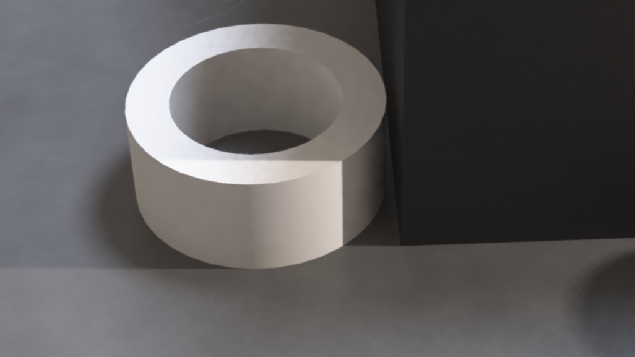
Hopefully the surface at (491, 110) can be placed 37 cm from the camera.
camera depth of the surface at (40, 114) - 74 cm
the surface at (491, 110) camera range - 62 cm
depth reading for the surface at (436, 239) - 66 cm
